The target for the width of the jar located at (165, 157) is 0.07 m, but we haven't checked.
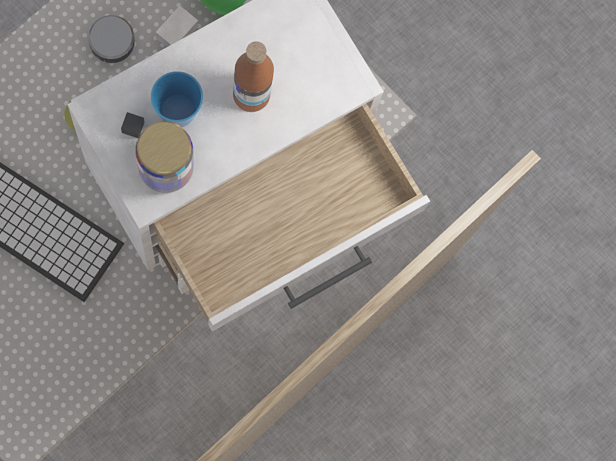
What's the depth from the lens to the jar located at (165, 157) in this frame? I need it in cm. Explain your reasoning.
Actual span ≈ 8.6 cm
Opposite edges: (136, 156), (193, 156)
Apparent span = 193 - 136 = 57 px
Focal length ≈ 1600 px
Depth = focal length · actual span / apparent span = 1600 · 8.6 / 57 = 241.4 cm
